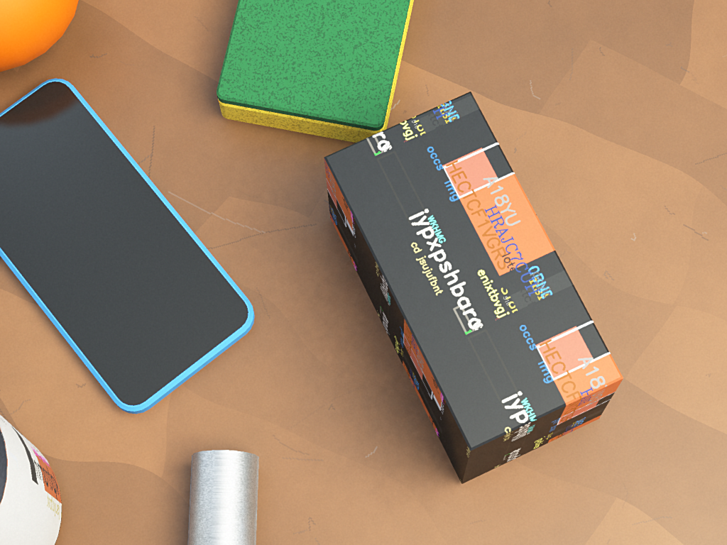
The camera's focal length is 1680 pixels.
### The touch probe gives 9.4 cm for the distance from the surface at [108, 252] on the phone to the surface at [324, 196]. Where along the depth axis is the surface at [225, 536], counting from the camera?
65.1 cm

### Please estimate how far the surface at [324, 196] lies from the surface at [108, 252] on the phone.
9.4 cm

